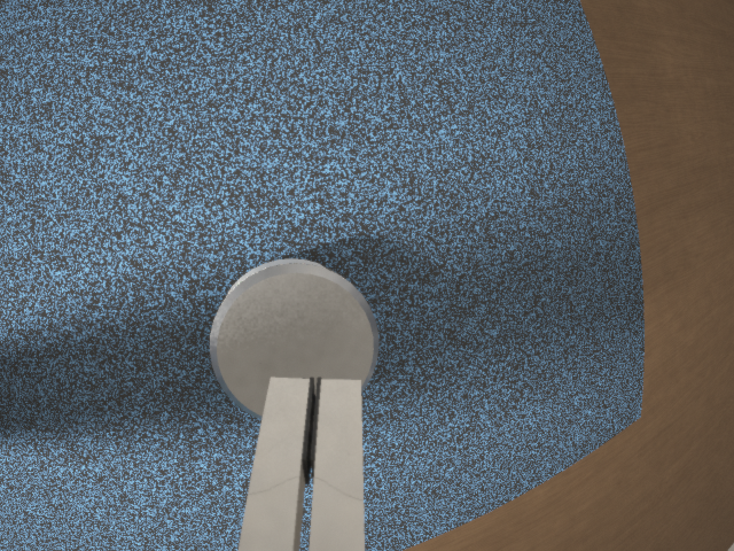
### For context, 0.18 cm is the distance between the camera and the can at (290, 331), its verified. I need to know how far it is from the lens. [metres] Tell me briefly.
Roughly 0.185 m. The 0.18 cm figure must have the wrong number or unit.

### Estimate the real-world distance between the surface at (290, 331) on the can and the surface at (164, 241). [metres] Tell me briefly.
I'd say 0.087 m.

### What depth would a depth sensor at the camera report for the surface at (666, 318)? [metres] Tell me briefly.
1.237 m, roughly.

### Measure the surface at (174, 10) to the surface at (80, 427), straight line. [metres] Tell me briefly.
Approximately 0.261 m.

